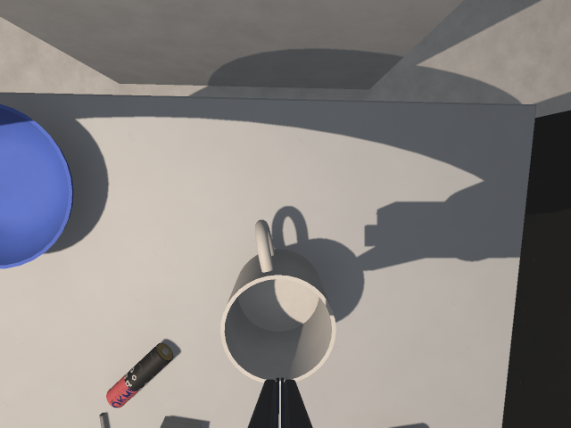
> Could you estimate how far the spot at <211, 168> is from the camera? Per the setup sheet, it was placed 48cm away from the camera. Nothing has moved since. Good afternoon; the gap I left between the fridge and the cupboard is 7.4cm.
The camera is 48cm from the spot at <211, 168>.
